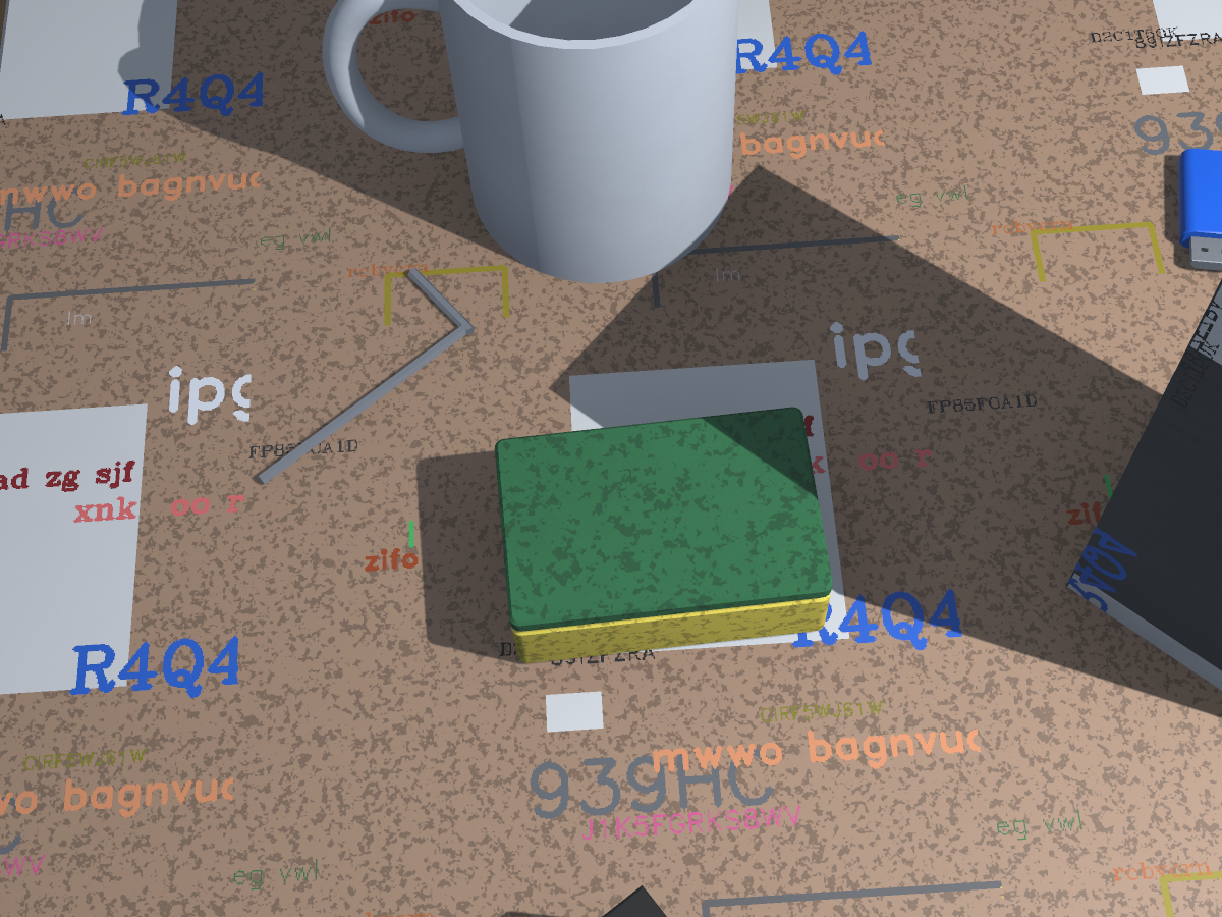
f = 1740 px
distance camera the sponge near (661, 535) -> 472 mm
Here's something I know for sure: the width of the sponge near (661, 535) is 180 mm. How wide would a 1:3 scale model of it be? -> 60 mm
